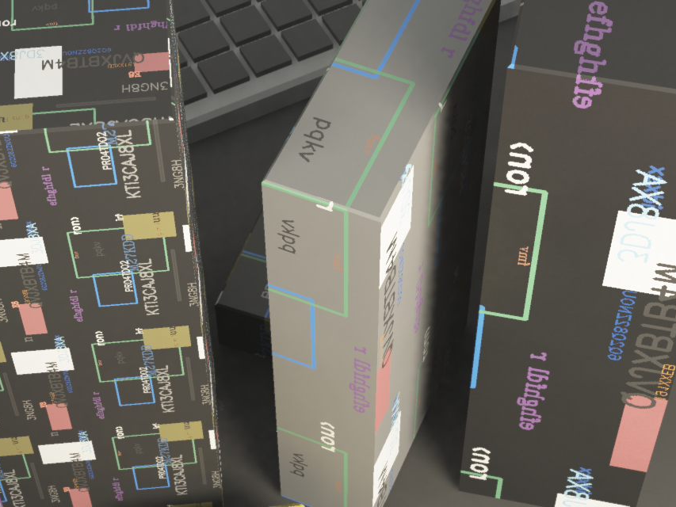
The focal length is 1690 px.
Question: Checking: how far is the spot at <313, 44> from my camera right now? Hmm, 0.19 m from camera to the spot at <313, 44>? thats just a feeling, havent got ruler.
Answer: ~0.691 m

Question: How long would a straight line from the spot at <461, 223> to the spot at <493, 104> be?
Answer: ~0.155 m

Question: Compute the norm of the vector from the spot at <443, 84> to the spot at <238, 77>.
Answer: ~0.227 m

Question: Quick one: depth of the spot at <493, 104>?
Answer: ~0.694 m

